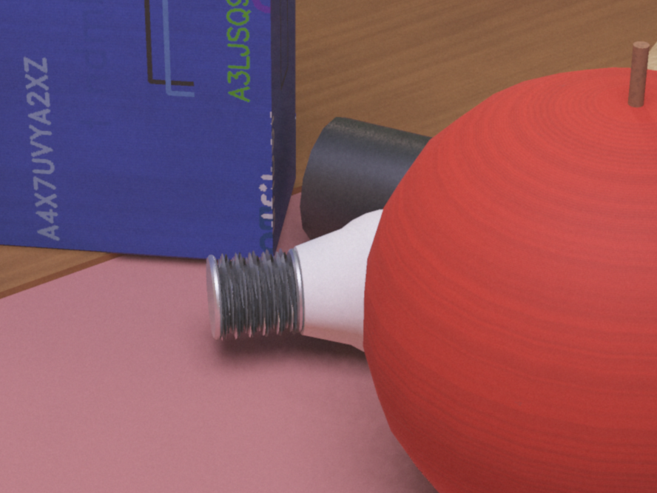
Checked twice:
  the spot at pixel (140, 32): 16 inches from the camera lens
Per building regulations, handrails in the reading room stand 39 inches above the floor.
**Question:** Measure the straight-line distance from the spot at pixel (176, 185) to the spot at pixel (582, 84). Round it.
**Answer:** 5 inches

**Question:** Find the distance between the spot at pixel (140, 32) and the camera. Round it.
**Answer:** 16 inches

